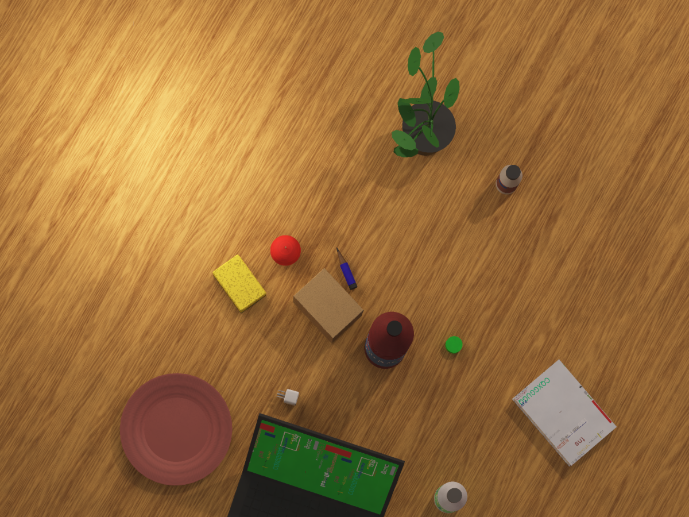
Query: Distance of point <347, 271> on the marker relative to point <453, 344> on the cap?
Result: 1 ft.
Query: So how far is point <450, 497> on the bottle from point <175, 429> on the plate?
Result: 2 ft.
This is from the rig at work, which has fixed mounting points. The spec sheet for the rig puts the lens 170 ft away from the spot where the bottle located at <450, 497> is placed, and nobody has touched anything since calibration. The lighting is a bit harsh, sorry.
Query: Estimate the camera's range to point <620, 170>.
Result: 14 ft.
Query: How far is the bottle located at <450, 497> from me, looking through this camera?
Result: I think there's been a mix-up: it looks like 13 ft, not 170 ft.
